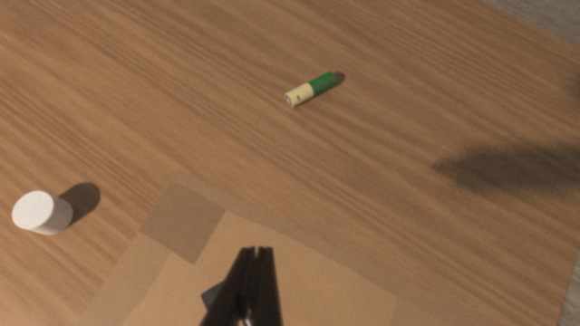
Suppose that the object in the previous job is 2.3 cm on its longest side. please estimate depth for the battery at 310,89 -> Roughly 29.4 cm.
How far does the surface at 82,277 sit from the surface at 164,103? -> 15.6 cm
